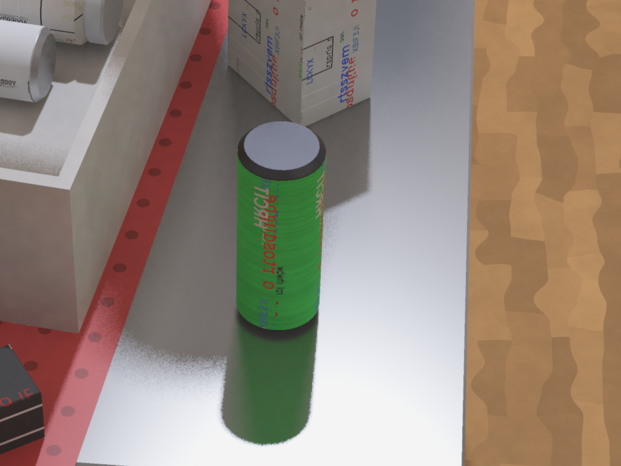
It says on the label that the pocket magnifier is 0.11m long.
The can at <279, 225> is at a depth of 1.31m.
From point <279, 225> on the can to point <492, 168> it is 1.44m.
